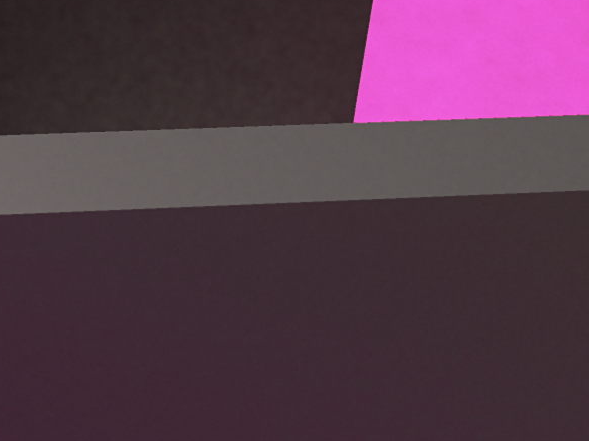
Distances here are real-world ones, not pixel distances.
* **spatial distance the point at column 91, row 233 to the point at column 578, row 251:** 9.5 cm
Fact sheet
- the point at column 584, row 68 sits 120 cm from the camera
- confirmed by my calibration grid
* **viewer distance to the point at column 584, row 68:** 120 cm
